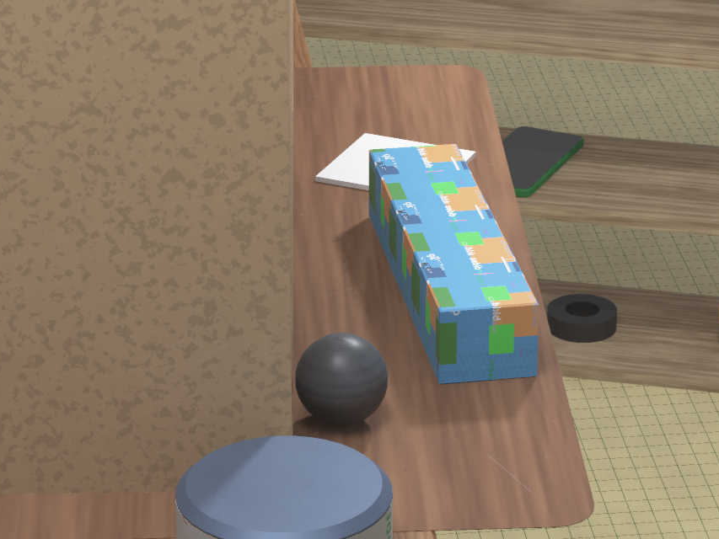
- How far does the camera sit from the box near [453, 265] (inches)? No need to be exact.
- The distance between the lens and the box near [453, 265] is 52 inches.
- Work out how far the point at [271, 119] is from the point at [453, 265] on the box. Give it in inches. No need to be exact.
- Straight-line distance, the point at [453, 265] on the box to the point at [271, 119]: 8 inches.
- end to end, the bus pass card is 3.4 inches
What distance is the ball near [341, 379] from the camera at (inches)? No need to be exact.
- Seen from the camera, the ball near [341, 379] lies at a depth of 48 inches.
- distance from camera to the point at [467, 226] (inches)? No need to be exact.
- The range from the camera to the point at [467, 226] is 53 inches.
